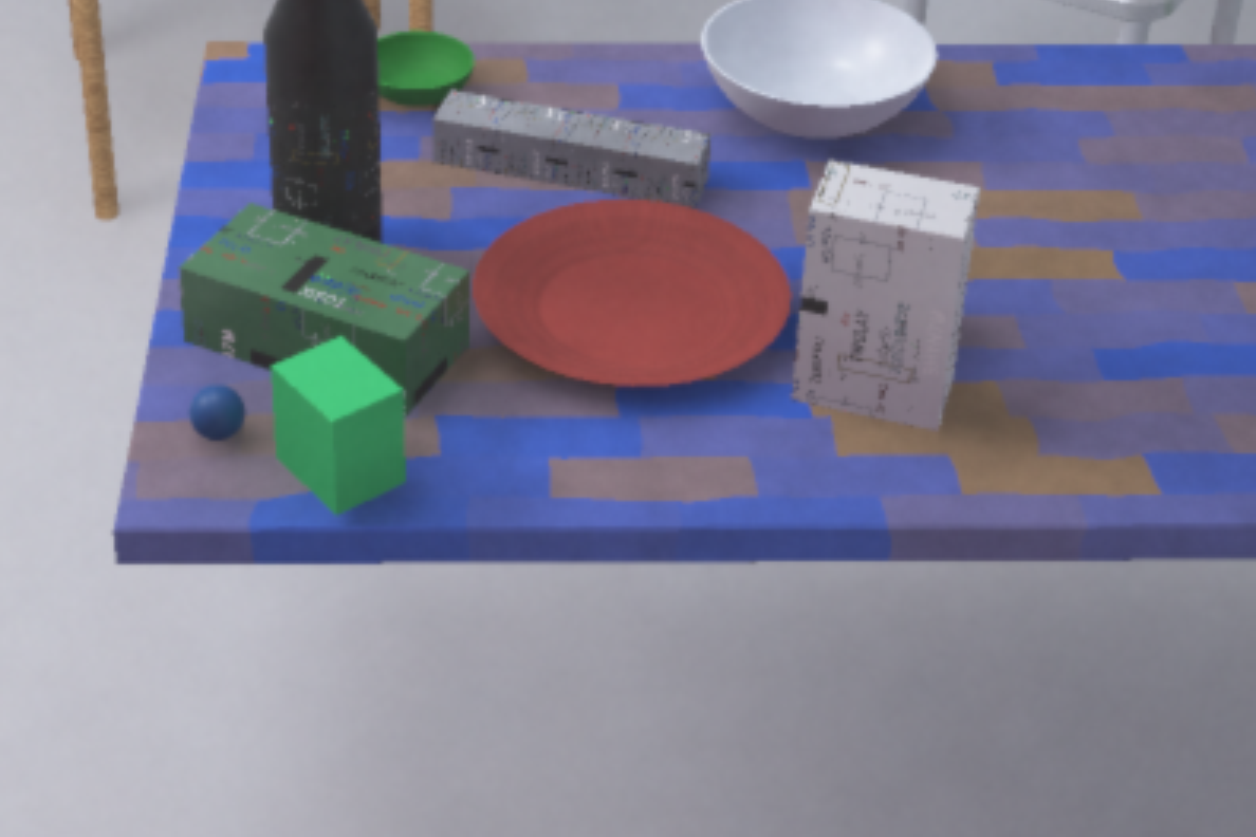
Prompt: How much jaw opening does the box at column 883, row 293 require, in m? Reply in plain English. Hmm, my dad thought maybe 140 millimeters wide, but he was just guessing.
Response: Close to 0.1 m.

